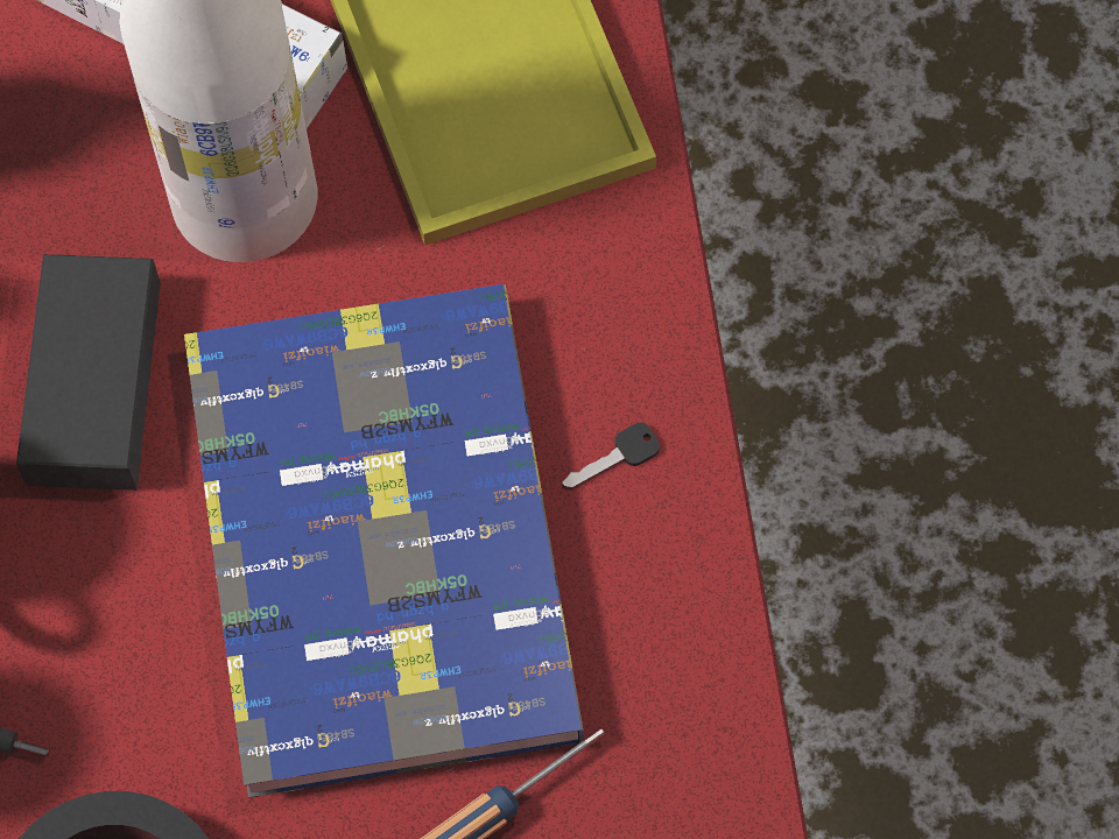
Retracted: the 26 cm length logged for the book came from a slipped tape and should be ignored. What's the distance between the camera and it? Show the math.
Real size ≈ 23.9 cm
Opposite edges: (340, 310), (415, 770)
Size in pixels = √((415 - 340)² + (770 - 310)²) = 466 px
Focal length ≈ 3420 px
Depth = focal length · real size / size in pixels = 3420 · 23.9 / 466 = 175.4 cm
